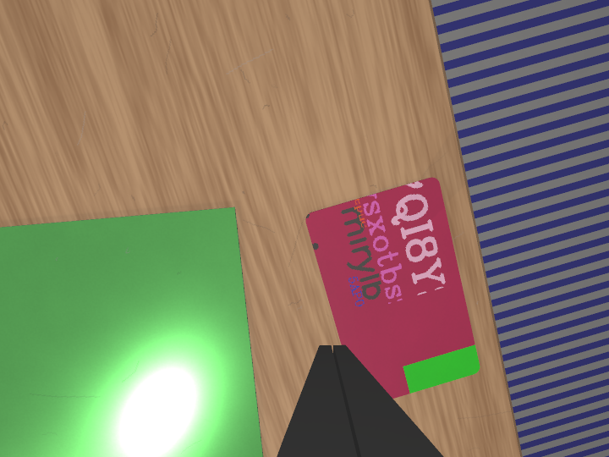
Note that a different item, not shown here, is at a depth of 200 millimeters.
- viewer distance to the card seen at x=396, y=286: 133 millimeters
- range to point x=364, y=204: 127 millimeters
